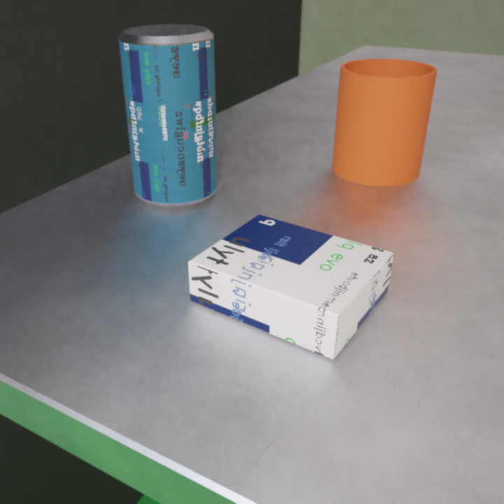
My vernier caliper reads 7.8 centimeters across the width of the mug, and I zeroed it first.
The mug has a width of 7.8 centimeters.
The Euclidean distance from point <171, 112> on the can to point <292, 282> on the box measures 18.3 centimeters.
